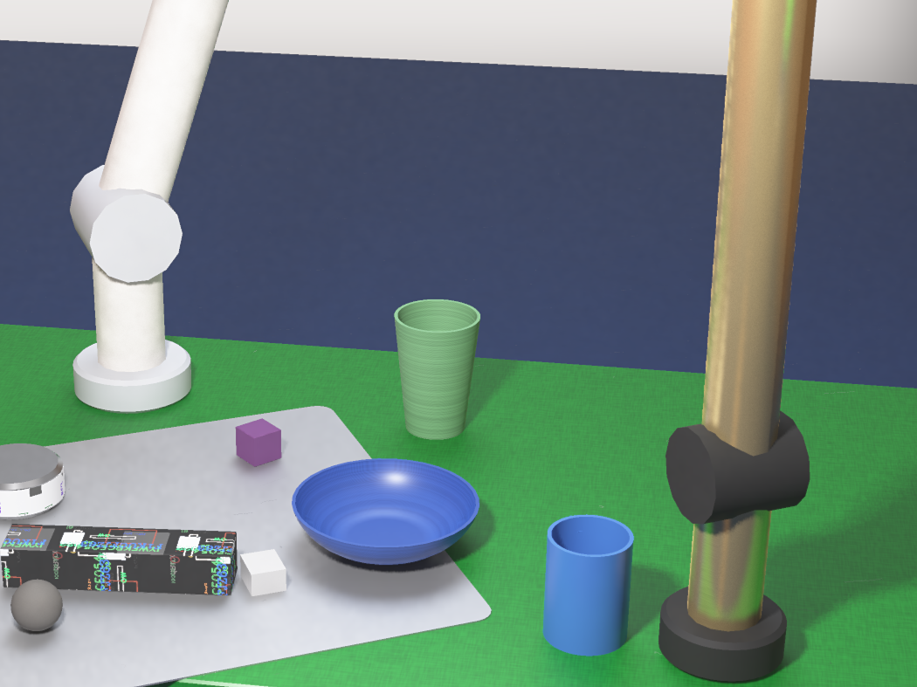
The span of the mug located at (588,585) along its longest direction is 0.4 feet.
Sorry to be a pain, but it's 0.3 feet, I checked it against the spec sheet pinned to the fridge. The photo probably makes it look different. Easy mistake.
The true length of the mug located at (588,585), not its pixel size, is 0.3 feet.
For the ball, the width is 0.1 feet.
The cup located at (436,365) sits 5 feet from the camera.
